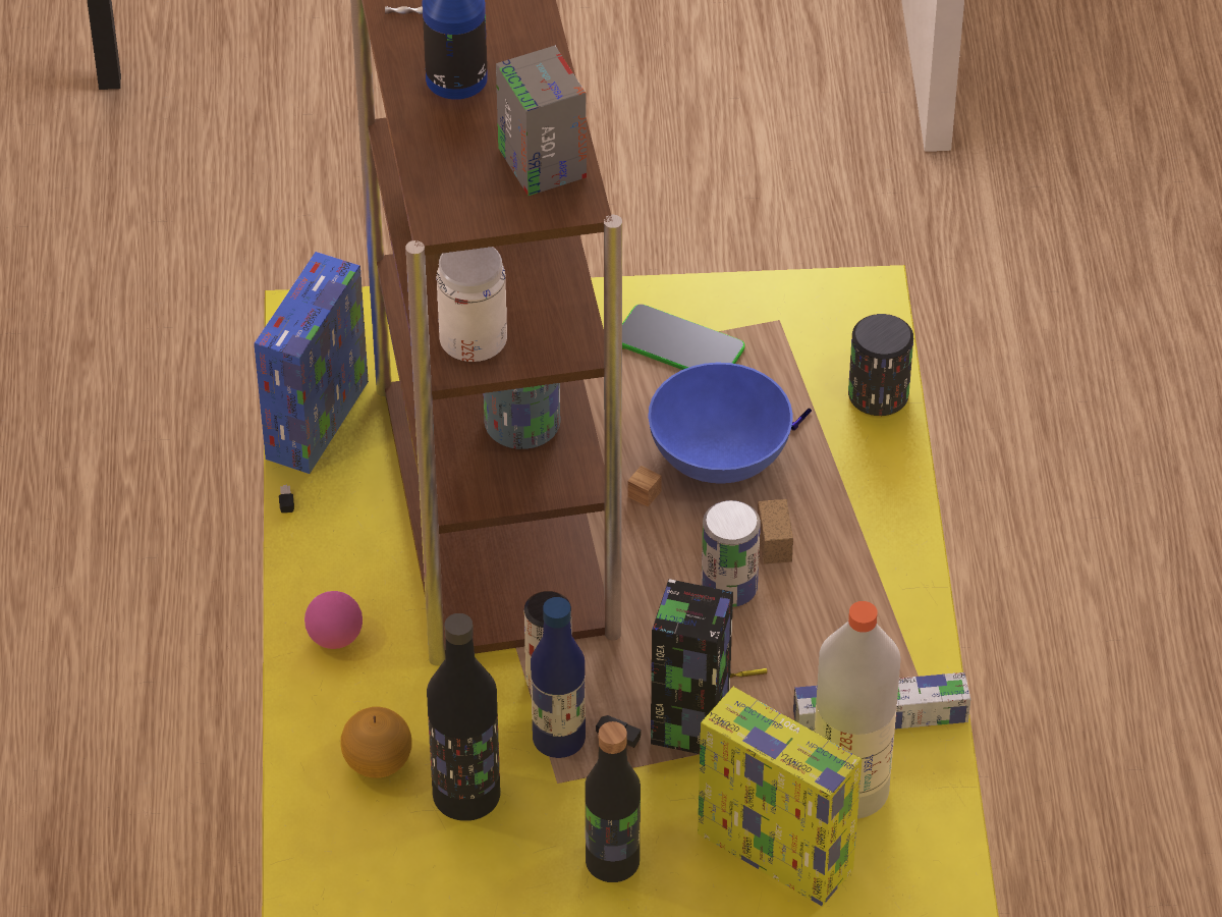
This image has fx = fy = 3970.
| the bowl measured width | 0.17 m |
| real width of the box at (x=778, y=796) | 0.19 m |
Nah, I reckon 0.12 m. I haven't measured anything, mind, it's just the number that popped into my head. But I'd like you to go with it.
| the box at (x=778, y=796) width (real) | 0.19 m |
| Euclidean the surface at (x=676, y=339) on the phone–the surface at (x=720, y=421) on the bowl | 0.14 m |
